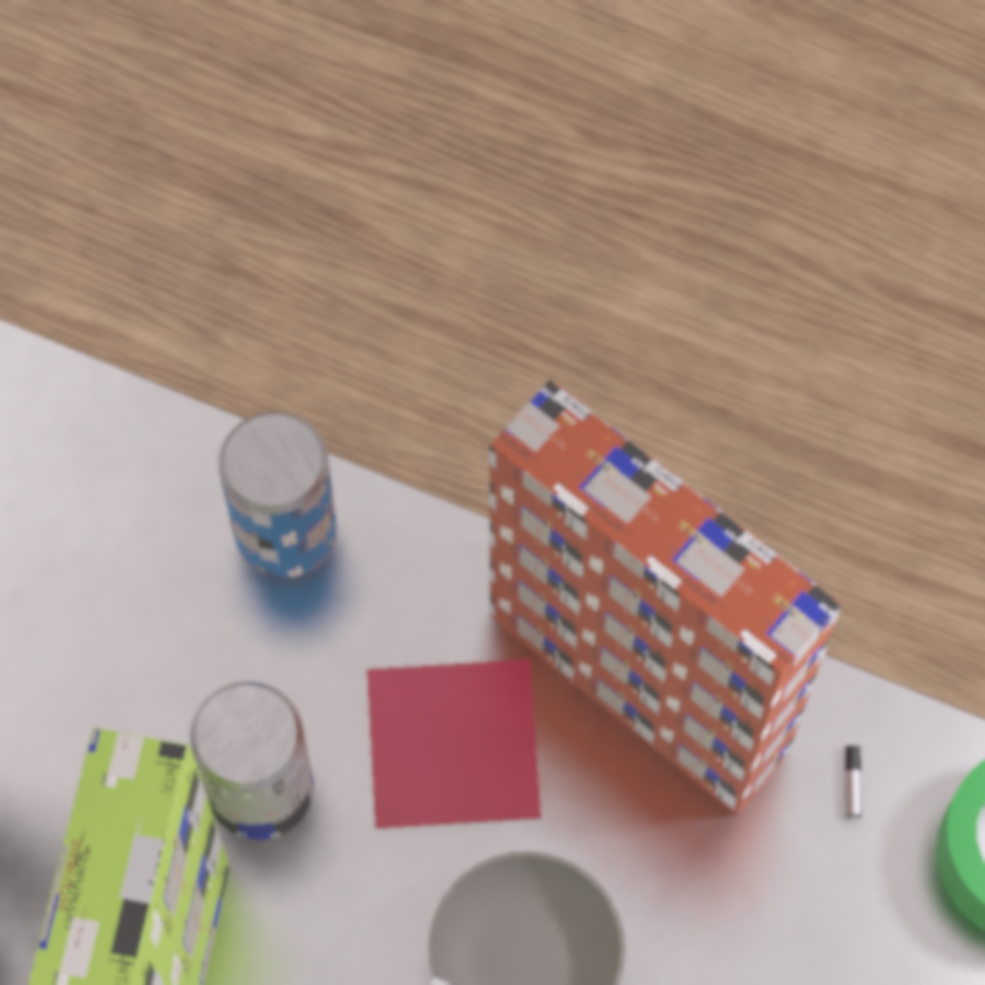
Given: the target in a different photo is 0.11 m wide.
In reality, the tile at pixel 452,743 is 0.1 m wide.
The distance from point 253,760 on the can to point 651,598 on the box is 0.26 m.
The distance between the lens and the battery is 1.82 m.
